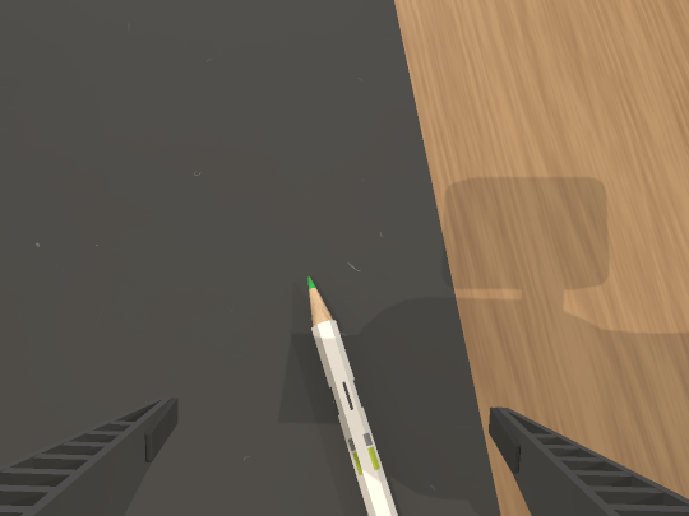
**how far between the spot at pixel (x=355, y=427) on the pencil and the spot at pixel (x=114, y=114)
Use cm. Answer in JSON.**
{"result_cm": 17.8}

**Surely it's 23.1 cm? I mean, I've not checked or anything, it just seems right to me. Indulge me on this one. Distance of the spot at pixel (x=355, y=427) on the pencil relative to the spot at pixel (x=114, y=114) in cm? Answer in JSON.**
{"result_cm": 17.8}

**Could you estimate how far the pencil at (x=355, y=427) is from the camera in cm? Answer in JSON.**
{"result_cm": 22.4}

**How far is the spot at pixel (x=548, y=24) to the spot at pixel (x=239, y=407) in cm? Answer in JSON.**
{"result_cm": 22.8}

